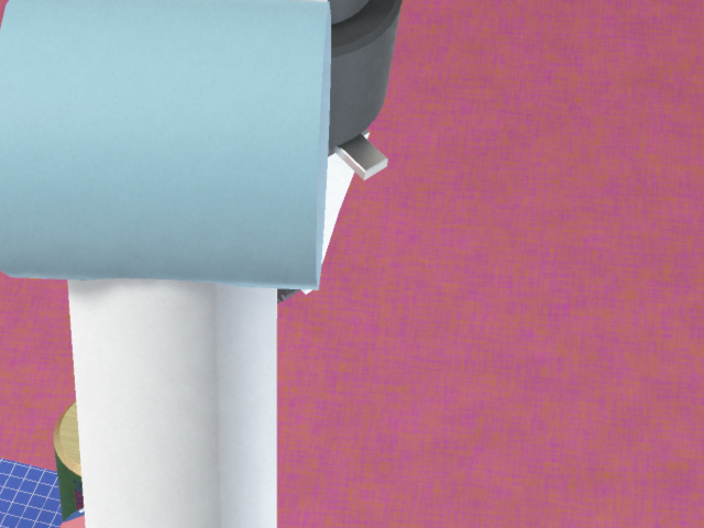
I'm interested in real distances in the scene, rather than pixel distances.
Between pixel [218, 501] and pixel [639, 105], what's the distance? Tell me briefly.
roughly 214.4 cm
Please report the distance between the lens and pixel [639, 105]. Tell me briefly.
272.6 cm from the camera.
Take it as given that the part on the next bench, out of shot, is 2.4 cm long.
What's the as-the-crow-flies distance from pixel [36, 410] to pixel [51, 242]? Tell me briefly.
Around 182.9 cm, point to point.
